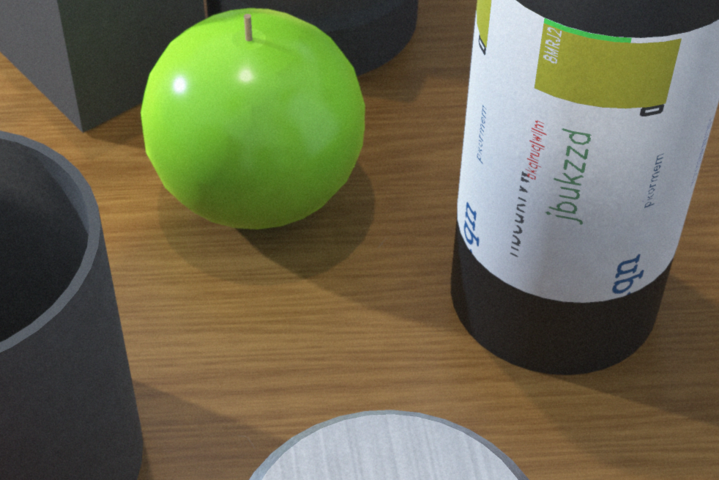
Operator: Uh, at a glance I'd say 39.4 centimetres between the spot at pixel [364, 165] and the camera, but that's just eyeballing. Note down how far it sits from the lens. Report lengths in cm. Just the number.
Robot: 52.3
